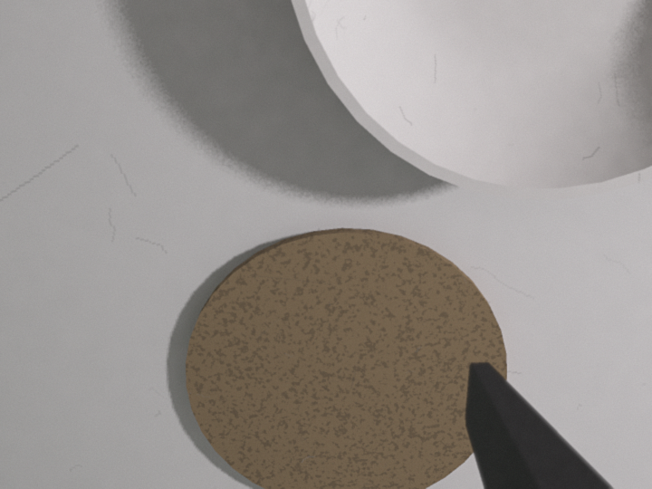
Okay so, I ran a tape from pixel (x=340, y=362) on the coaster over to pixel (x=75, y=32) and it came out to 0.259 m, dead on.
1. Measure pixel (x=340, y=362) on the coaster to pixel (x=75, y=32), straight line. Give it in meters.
0.259
